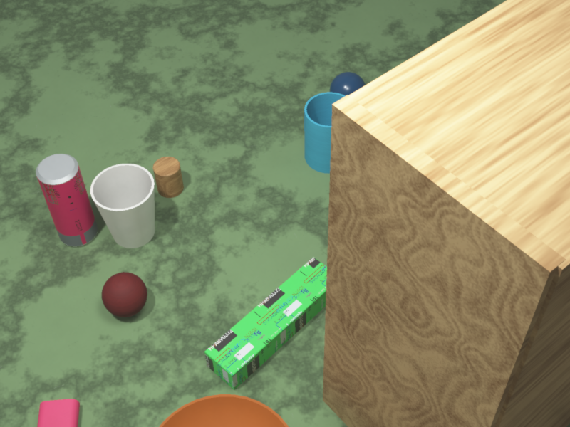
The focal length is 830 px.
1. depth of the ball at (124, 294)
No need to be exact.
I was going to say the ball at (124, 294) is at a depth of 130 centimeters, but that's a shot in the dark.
It's 101 centimeters away.
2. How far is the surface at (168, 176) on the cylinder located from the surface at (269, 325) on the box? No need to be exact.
I get 28 centimeters.
